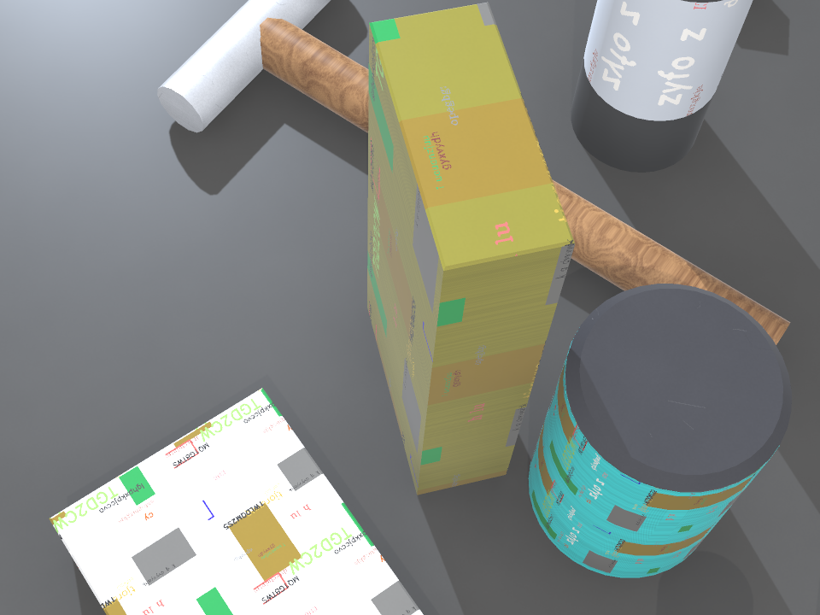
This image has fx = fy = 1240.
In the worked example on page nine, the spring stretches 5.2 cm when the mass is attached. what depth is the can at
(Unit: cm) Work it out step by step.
True size ~ 7.2 cm
Opposite edges: (565, 359), (735, 499)
Size in pixels = sqrt((735 - 565)**2 + (499 - 359)**2) = 220 px
Distance = focal length * true size / size in pixels = 1240 * 7.2 / 220 = 40.6 cm
